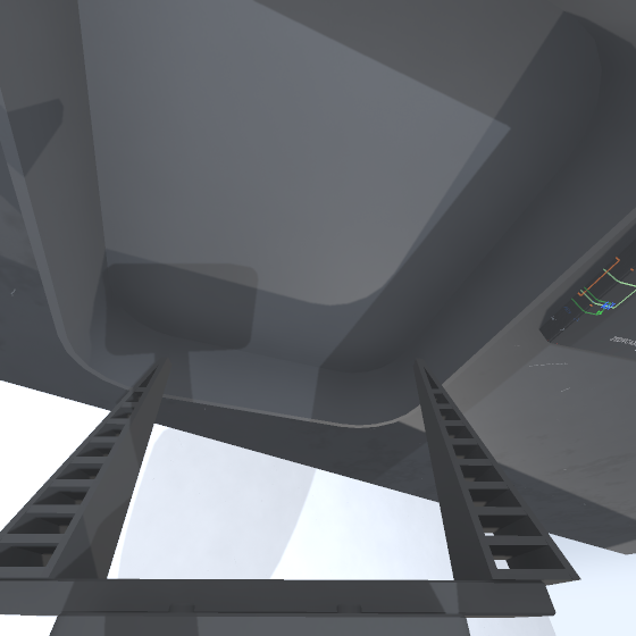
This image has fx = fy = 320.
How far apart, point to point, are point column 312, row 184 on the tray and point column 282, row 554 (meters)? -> 0.62 m.
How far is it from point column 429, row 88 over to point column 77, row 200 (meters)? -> 0.15 m.
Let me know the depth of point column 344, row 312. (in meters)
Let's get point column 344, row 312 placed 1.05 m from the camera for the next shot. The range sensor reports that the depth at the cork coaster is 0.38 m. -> 0.2 m.
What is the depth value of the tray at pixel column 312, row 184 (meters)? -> 0.14 m.
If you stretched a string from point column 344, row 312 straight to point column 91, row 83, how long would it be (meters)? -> 0.16 m.
